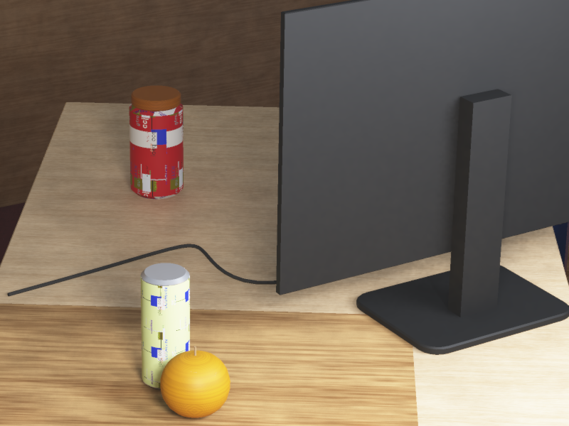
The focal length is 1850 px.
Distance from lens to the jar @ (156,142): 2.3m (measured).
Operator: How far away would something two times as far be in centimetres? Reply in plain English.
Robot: Going by the figure you gave, it's 460 cm.
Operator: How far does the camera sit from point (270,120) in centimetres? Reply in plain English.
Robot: The z-distance from the camera to point (270,120) is 261 cm.
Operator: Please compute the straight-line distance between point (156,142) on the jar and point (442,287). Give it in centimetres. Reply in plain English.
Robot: The Euclidean distance from point (156,142) on the jar to point (442,287) measures 43 cm.
